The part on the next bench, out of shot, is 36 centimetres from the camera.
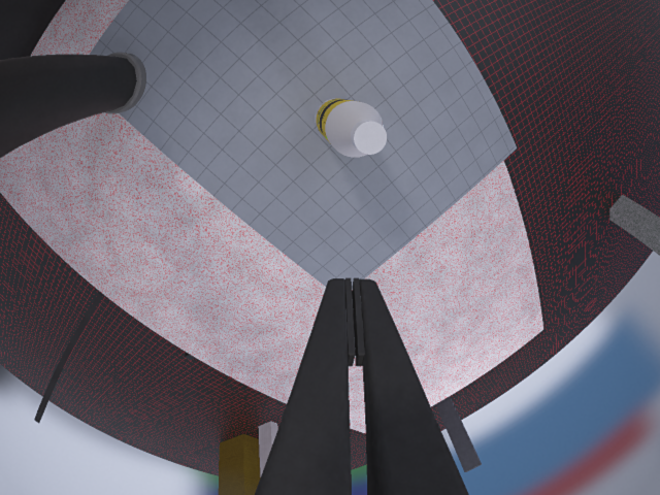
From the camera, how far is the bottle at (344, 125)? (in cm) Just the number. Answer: 25.5
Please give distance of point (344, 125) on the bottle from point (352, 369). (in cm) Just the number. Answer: 60.4
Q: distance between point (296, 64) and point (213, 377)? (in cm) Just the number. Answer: 231.6
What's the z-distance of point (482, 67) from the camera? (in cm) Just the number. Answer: 116.5
